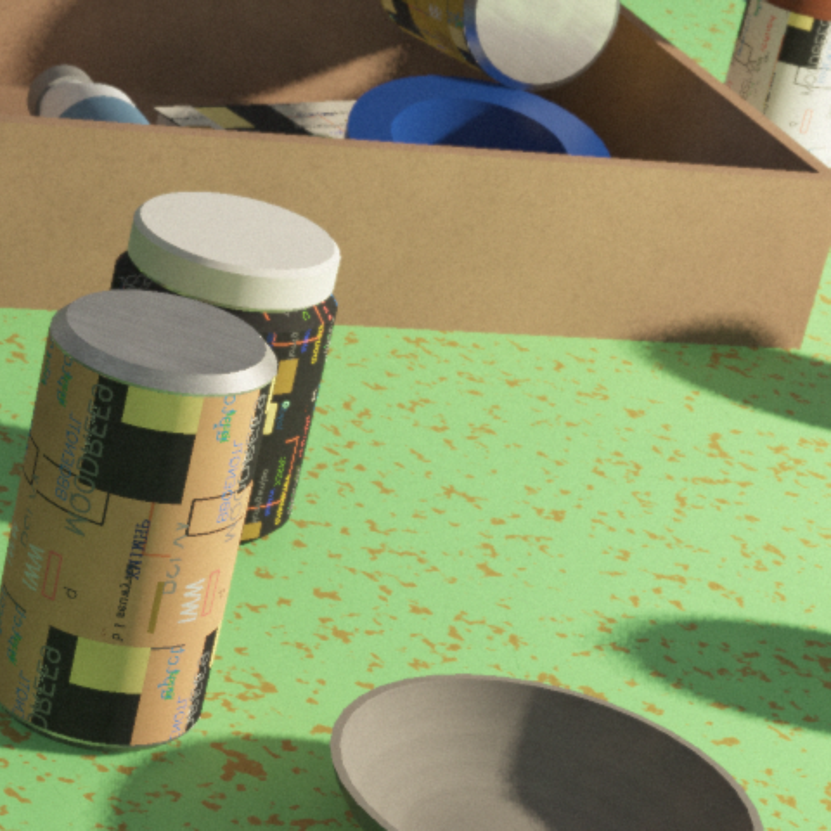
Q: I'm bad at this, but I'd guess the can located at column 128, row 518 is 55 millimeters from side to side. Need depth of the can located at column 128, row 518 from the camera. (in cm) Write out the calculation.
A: Physical size ≈ 6.5 cm
Opposite edges: (16, 499), (238, 543)
Apparent size = √((238 − 16)² + (543 − 499)²) = 226 px
Focal length ≈ 3260 px
Distance from the camera = focal length × physical size ÷ apparent size = 3260 × 6.5 ÷ 226 = 93.8 cm
